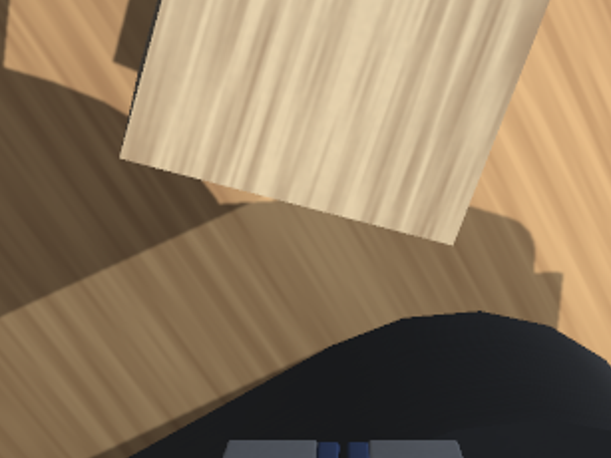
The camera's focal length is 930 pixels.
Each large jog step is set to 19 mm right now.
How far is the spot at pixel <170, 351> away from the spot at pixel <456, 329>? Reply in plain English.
~37 mm
